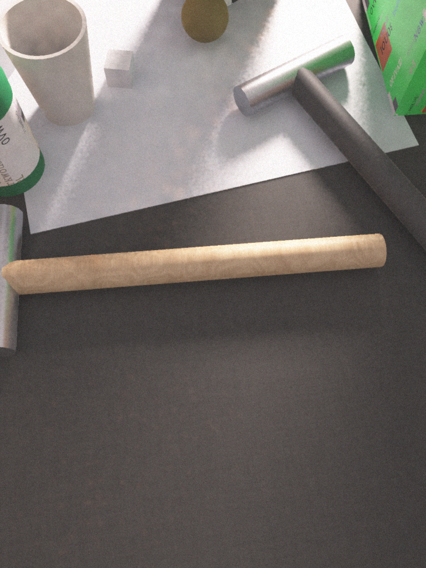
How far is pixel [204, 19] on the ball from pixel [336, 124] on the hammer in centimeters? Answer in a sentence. Going straight from pixel [204, 19] on the ball to pixel [336, 124] on the hammer covers 14.8 centimeters.
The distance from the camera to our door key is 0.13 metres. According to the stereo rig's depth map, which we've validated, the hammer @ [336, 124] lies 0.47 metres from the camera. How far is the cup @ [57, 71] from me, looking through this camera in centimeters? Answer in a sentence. Seen from the camera, the cup @ [57, 71] lies at a depth of 42.5 centimeters.
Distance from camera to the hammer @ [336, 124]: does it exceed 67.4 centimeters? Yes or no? No.
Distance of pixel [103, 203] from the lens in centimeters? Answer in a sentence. The depth of pixel [103, 203] is 46.6 centimeters.
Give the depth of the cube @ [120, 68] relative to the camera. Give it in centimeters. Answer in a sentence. The camera sees the cube @ [120, 68] at a depth of 49.3 centimeters.
